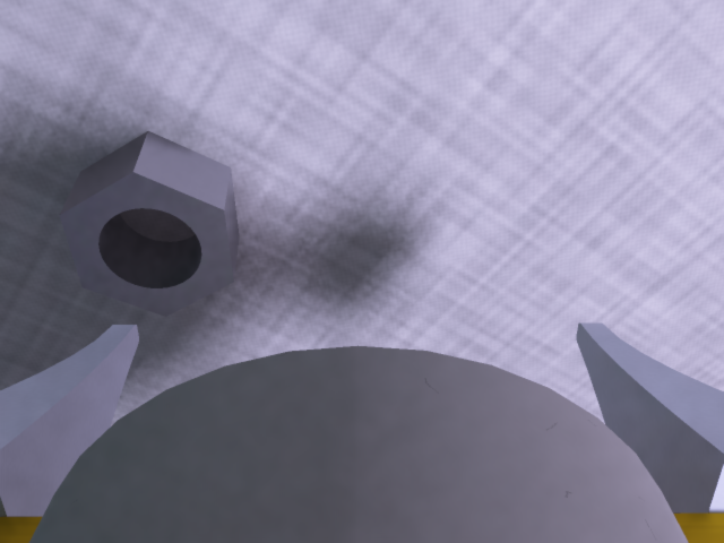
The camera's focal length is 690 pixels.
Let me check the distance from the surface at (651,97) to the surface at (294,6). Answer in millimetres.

93 mm

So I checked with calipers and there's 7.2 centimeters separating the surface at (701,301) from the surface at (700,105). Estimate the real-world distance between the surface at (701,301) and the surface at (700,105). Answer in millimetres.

72 mm

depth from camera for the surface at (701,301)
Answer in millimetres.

224 mm

